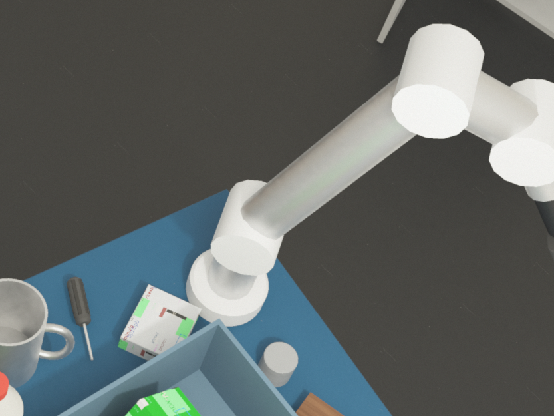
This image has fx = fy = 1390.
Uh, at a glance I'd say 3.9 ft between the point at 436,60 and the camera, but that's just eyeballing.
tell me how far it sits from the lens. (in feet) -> 4.4
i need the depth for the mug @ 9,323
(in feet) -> 5.5
